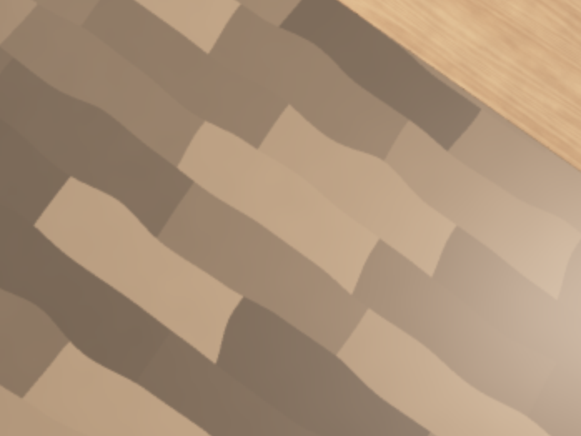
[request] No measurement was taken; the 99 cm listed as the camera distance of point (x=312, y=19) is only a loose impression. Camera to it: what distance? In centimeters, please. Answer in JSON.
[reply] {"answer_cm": 46.7}
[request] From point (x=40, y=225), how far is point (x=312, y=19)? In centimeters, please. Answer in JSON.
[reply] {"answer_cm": 18.3}
